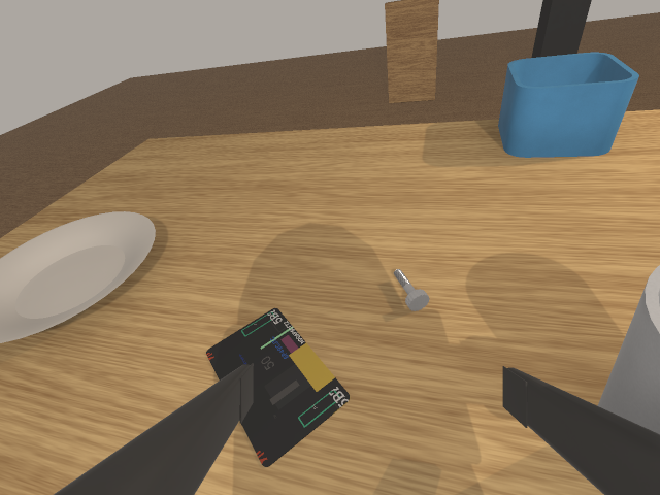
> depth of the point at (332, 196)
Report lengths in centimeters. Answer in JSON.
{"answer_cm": 34.4}
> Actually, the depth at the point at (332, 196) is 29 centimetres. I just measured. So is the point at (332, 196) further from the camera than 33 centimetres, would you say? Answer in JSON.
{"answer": false}
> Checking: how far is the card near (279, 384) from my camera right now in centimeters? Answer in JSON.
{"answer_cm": 16.4}
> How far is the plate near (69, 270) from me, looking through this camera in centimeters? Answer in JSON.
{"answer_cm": 26}
